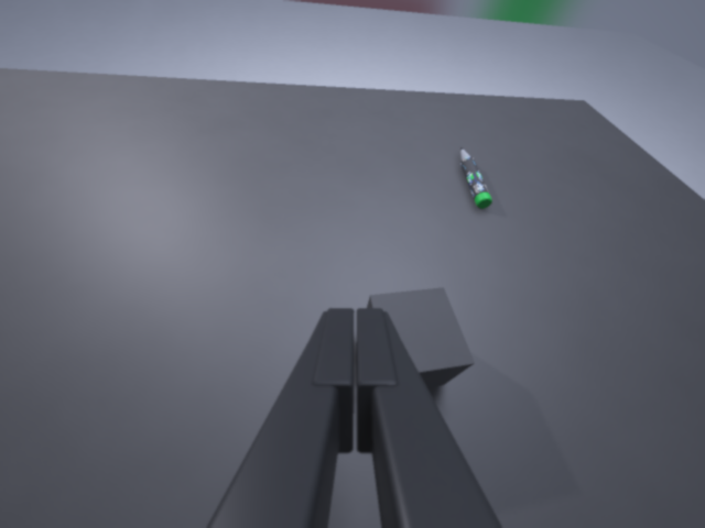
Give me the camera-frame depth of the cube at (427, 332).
152 millimetres
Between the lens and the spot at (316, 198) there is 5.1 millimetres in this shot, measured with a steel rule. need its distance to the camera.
That 5.1 millimetres doesn't fit this picture. I'd estimate 272 millimetres.
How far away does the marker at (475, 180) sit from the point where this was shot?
291 millimetres
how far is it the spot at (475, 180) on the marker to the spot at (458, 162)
52 millimetres
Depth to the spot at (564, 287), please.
236 millimetres
